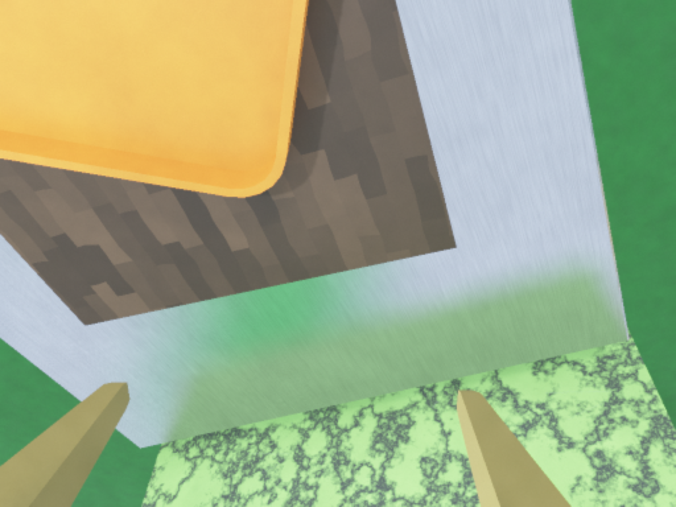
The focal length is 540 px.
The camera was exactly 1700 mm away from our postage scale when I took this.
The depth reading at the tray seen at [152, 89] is 380 mm.
